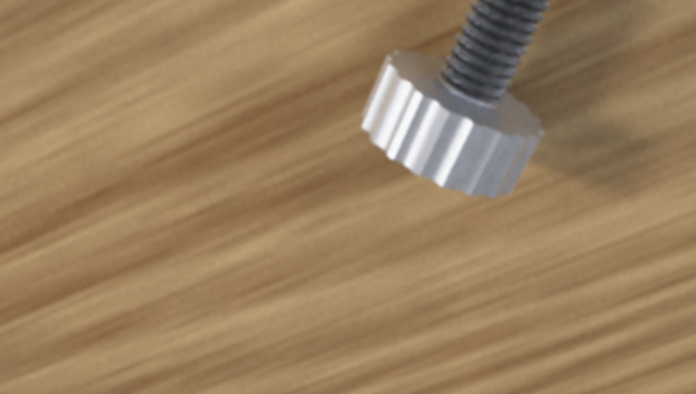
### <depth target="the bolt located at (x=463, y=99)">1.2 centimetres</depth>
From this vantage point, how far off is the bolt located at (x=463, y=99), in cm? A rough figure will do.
It looks closer to 21 centimetres, so I'd double-check that 1.2 centimetres.

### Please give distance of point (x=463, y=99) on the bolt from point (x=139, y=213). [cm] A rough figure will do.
Around 12 centimetres, point to point.

